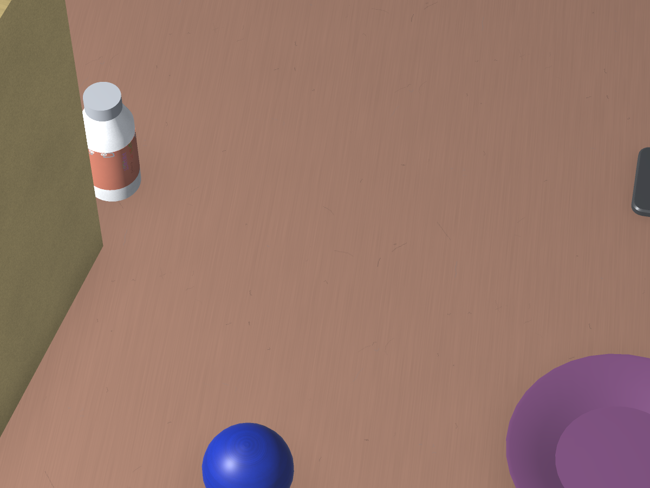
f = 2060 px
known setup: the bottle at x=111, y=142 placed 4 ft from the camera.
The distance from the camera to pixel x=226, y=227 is 4 ft.
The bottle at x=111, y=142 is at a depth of 4 ft.
